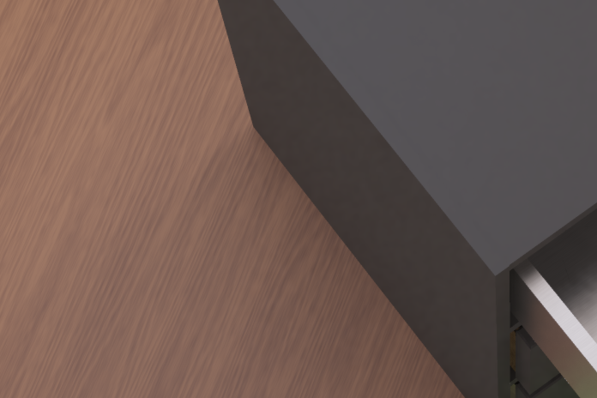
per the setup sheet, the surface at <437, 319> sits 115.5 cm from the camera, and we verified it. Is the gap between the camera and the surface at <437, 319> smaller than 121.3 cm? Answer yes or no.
Yes
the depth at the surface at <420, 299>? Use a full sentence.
In camera coordinates, the surface at <420, 299> has a depth of 116.2 cm.
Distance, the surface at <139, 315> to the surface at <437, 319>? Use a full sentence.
As the crow flies, the surface at <139, 315> to the surface at <437, 319> is 20.1 cm.
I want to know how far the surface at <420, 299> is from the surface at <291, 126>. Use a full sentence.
A straight line from the surface at <420, 299> to the surface at <291, 126> would be 11.9 cm long.
